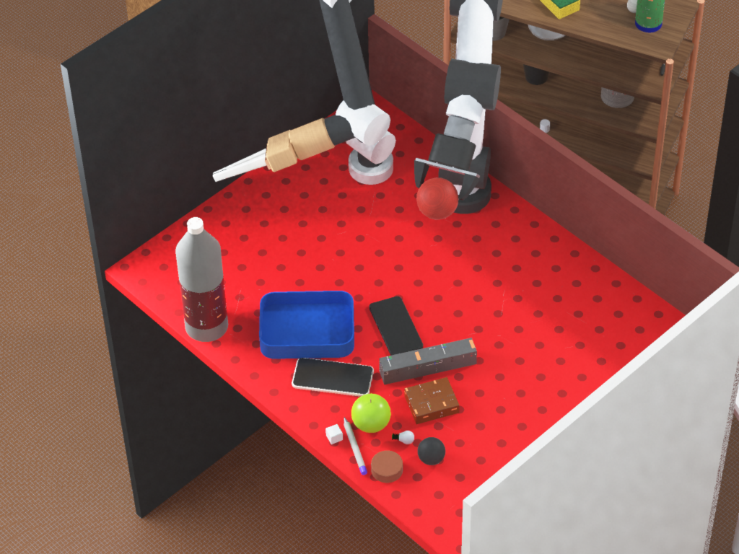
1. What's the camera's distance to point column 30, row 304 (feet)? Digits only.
18.7
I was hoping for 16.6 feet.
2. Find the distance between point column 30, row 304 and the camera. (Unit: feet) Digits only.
18.7
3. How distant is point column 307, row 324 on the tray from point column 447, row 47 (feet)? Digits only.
4.2
